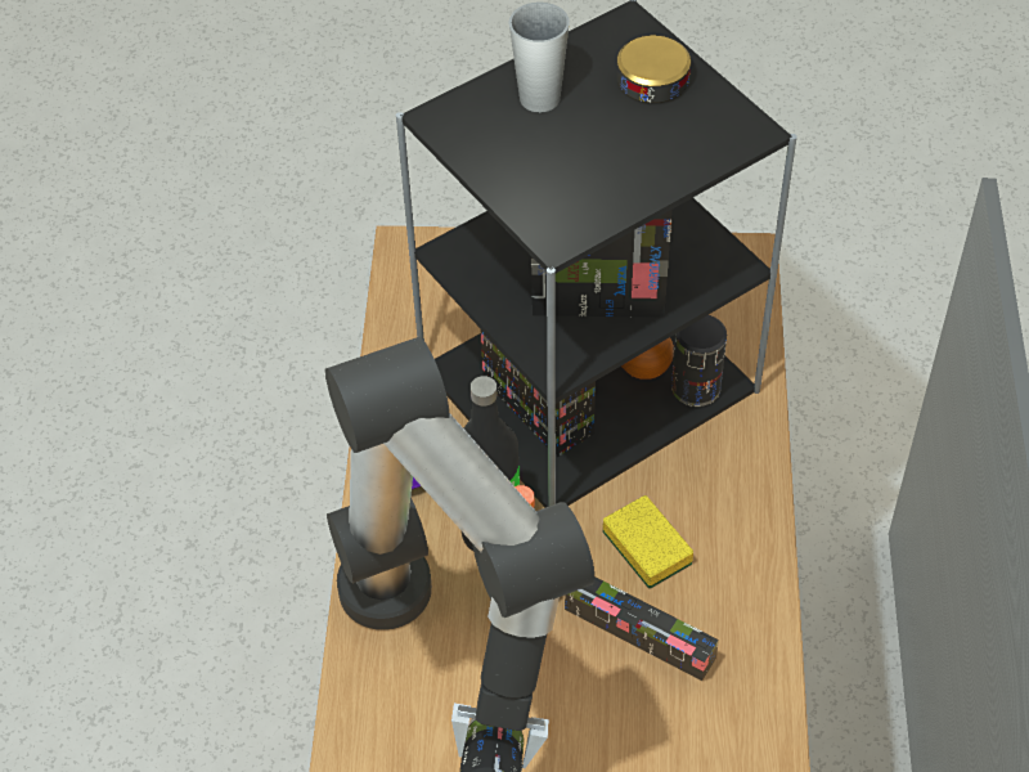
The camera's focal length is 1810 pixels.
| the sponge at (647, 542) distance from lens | 2.26 meters. |
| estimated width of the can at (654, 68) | 0.08 meters. |
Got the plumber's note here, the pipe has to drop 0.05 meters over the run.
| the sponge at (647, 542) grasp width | 0.07 meters. |
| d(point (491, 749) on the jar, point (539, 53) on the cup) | 0.76 meters. |
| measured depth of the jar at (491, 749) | 1.87 meters. |
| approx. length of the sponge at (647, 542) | 0.11 meters. |
